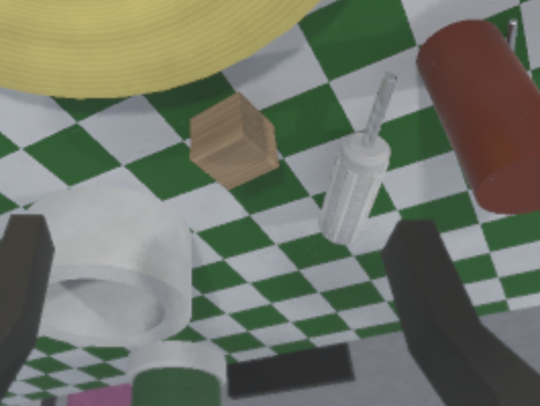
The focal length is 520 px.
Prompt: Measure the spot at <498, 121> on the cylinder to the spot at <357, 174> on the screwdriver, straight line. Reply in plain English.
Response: It's about 0.077 m.

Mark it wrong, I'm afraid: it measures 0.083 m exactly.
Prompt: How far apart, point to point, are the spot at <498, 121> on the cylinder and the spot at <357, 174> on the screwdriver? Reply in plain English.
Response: Based on your figure, 0.083 m.

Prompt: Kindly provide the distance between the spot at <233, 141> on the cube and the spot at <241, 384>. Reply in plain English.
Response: Straight line: 1.735 m.

